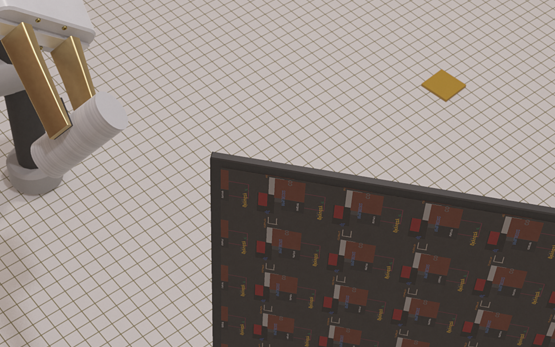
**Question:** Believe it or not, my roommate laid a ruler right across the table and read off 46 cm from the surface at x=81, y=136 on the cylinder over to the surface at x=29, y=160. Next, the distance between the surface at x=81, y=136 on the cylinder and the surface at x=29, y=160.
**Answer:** Straight line: 46 cm.

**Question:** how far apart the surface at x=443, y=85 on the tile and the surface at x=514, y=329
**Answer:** I get 63.8 cm.

